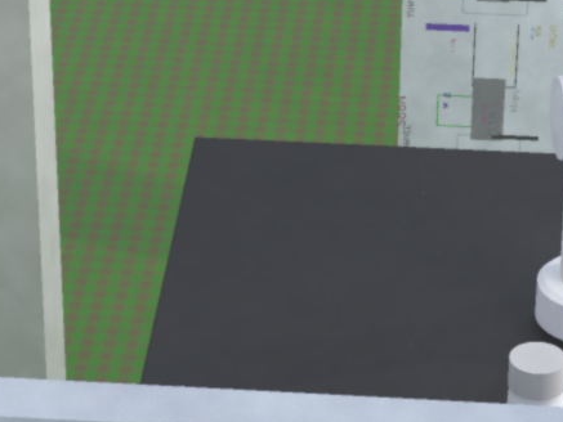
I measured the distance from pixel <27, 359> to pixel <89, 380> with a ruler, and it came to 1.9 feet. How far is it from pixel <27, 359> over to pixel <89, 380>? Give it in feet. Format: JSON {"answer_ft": 1.9}
